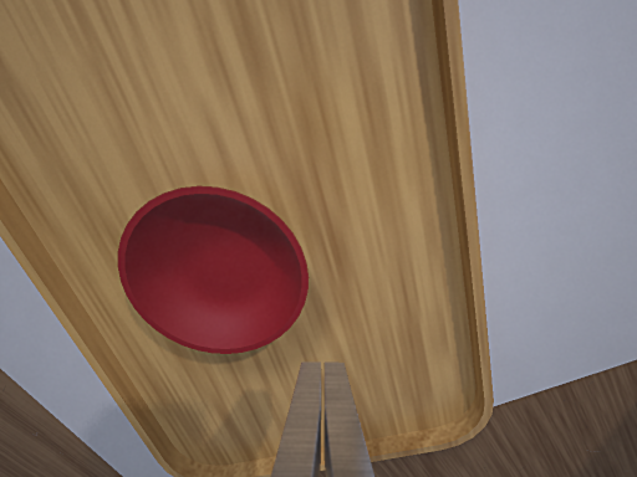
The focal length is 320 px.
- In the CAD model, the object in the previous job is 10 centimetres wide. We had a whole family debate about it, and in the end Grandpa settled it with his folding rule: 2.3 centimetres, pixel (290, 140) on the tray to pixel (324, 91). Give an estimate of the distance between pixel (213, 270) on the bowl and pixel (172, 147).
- 5.6 centimetres.
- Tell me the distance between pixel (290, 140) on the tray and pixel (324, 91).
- 2.3 centimetres.
